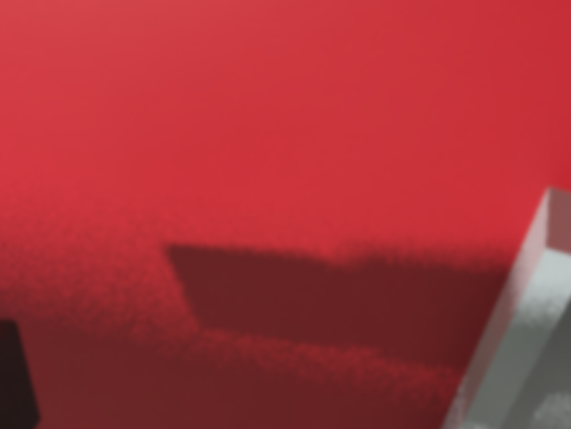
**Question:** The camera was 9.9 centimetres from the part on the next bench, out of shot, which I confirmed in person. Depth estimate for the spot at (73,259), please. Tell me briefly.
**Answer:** The spot at (73,259) sits 16.7 centimetres from the camera.

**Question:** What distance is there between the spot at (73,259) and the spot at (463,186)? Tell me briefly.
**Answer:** A string stretched from the spot at (73,259) to the spot at (463,186) would measure 9.1 centimetres.

